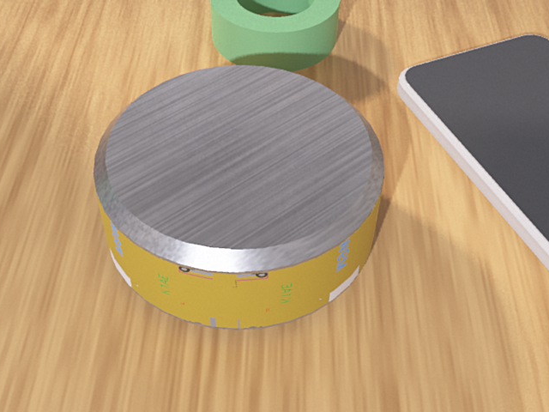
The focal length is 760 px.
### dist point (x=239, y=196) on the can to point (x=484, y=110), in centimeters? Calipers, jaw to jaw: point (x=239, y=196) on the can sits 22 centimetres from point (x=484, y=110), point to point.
22 centimetres.

